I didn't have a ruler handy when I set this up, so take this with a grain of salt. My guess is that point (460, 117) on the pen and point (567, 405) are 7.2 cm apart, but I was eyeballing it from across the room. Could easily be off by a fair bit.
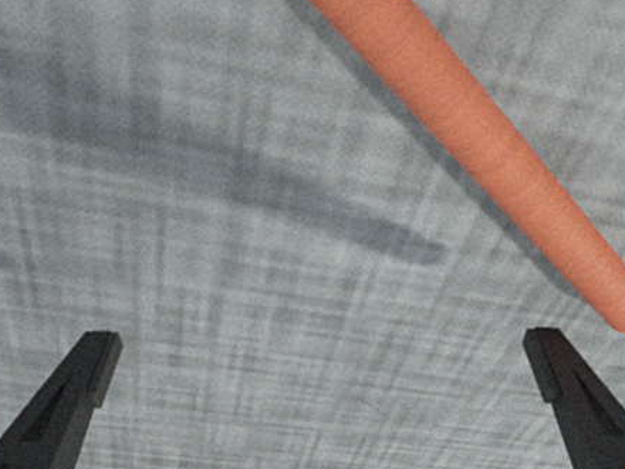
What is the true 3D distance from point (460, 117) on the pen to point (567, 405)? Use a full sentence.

Measured in 3D, the distance from point (460, 117) on the pen to point (567, 405) is 5.2 cm.

